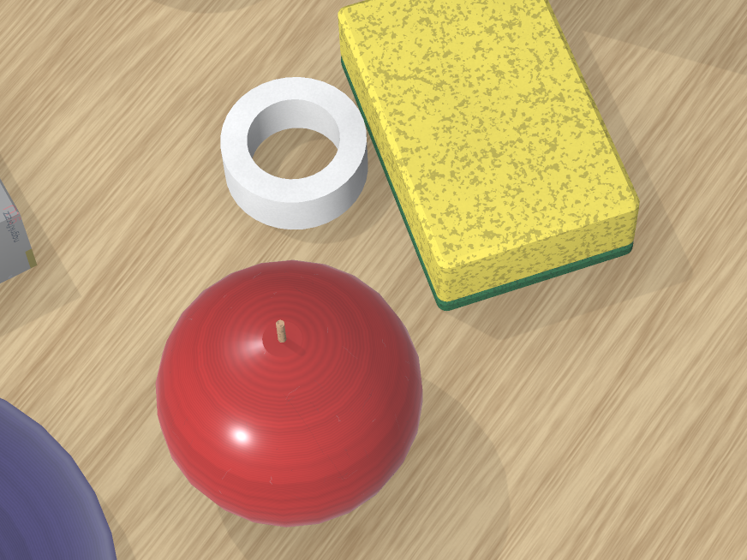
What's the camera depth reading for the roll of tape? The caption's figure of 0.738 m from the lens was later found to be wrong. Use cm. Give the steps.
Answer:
Actual size ≈ 5.0 cm
Edges: (221, 156), (367, 149)
Apparent size = √((367 − 221)² + (156 − 149)²) = 146 px
Focal length ≈ 2280 px
Distance = focal length × actual size ÷ apparent size = 2280 × 5.0 ÷ 146 = 78.1 cm
